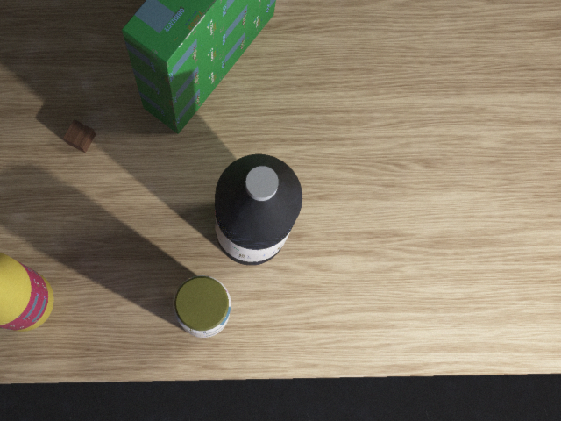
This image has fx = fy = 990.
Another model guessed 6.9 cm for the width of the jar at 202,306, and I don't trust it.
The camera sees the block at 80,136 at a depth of 121.5 cm.
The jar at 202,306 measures 6.2 cm across.
